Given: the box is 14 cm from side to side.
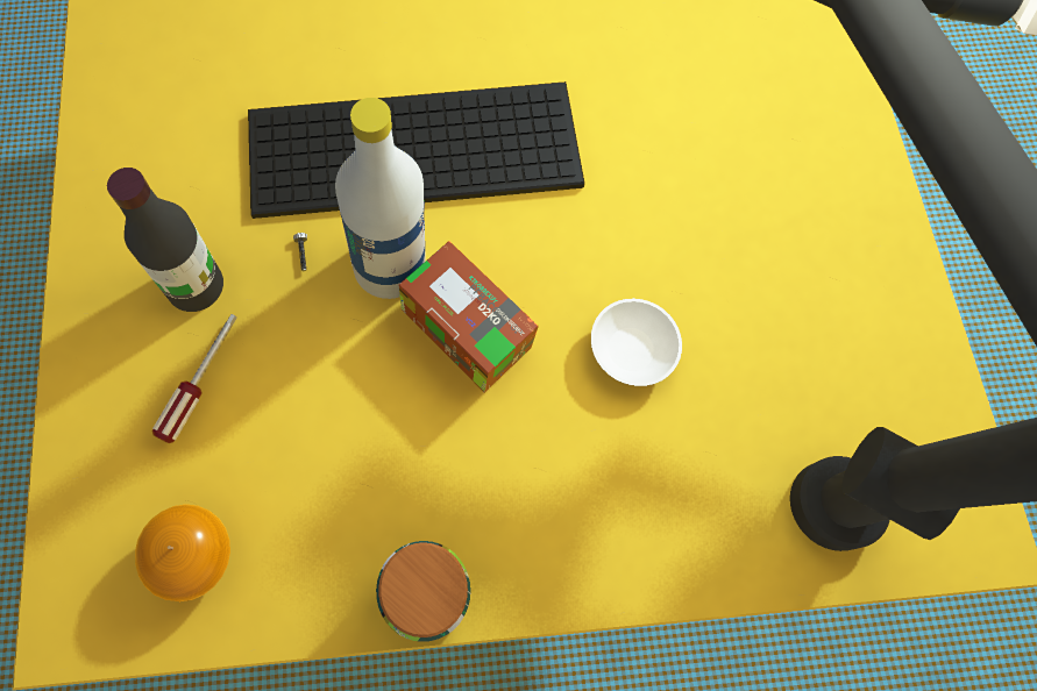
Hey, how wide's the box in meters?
0.14 m.
